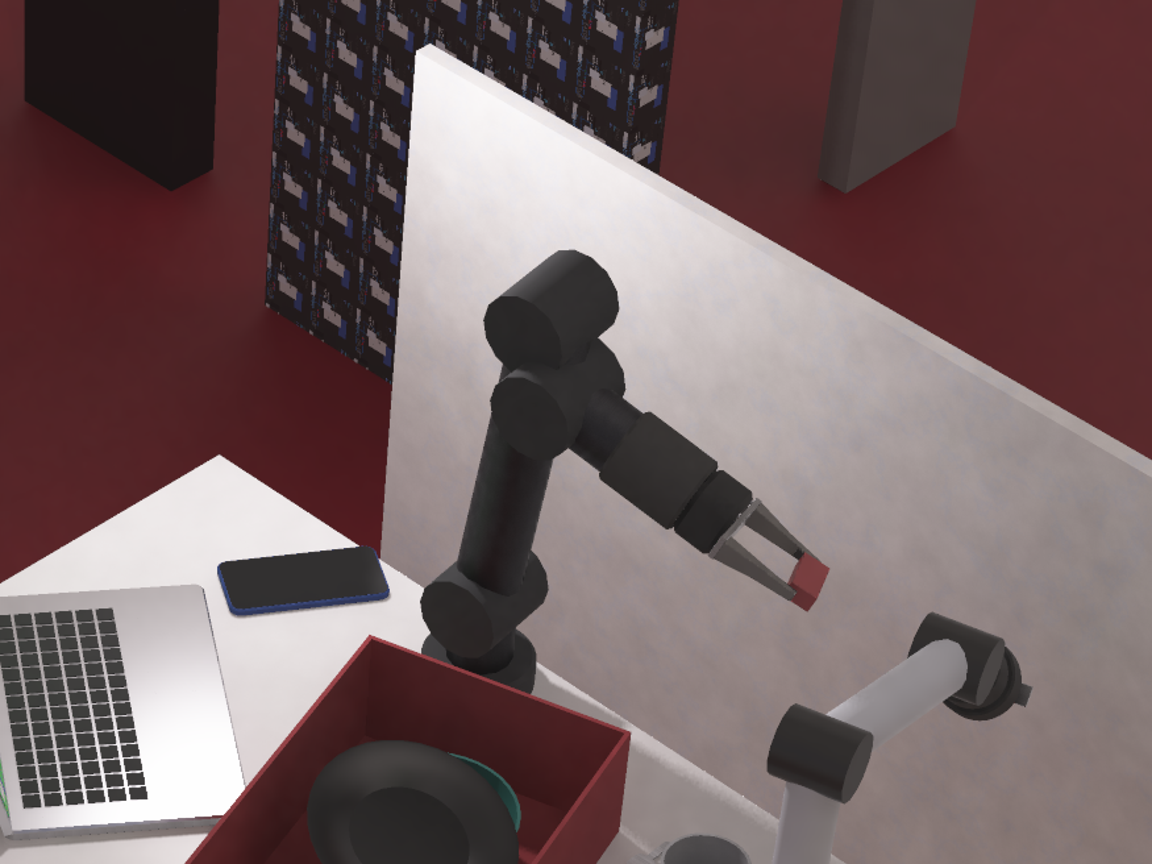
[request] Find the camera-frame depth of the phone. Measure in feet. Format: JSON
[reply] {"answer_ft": 14}
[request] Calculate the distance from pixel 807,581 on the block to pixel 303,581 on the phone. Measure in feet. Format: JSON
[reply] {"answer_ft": 2}
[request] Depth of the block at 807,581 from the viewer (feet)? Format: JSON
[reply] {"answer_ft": 12.7}
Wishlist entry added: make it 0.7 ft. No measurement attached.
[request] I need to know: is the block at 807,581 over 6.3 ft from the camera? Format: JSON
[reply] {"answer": true}
